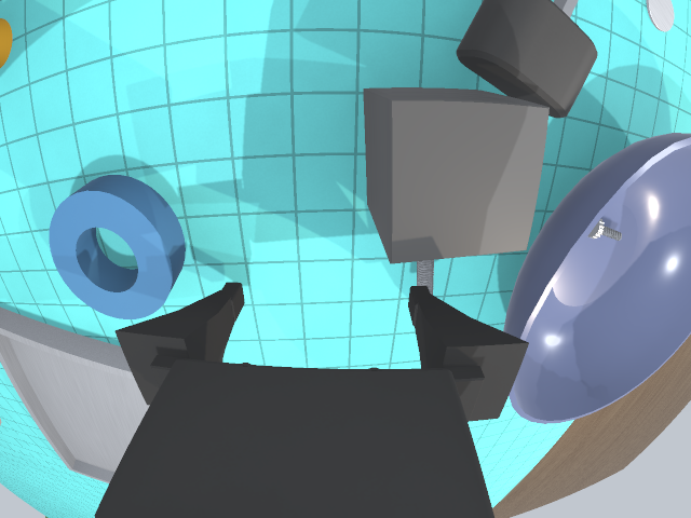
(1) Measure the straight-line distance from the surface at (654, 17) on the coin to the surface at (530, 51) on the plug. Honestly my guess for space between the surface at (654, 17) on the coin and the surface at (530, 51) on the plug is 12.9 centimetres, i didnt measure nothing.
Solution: Close to 11.9 centimetres.
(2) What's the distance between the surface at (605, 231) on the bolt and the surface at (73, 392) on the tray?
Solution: Straight line: 35.7 centimetres.
